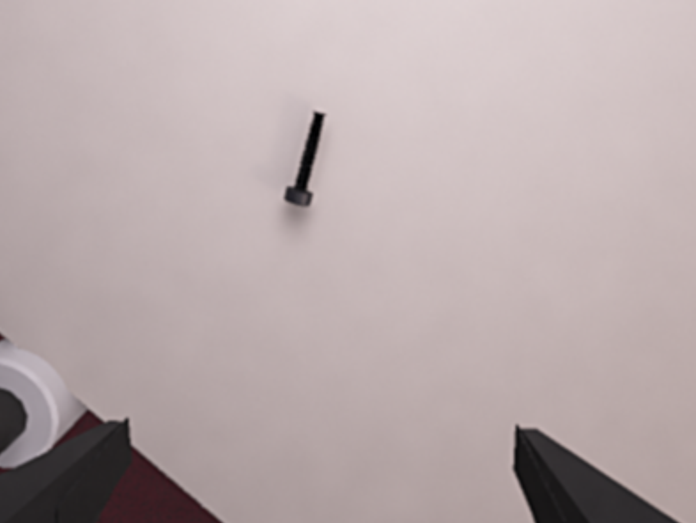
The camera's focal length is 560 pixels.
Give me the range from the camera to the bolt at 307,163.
366 mm.

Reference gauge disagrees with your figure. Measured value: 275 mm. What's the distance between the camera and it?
275 mm.

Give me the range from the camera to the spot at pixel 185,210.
294 mm.

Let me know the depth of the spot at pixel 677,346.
301 mm.

